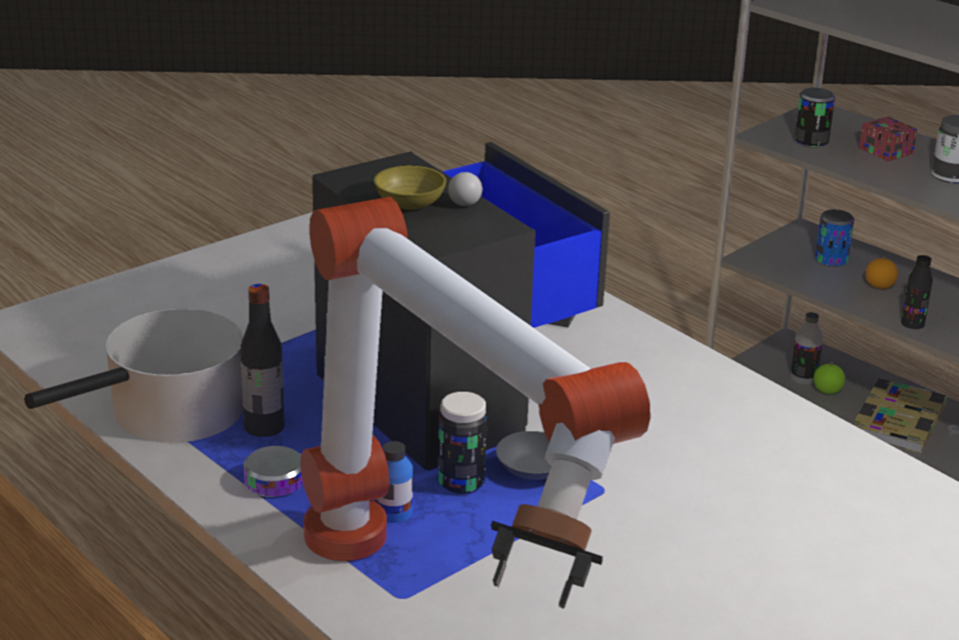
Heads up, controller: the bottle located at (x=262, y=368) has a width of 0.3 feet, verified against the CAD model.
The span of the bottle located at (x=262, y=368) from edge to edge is 0.3 feet.
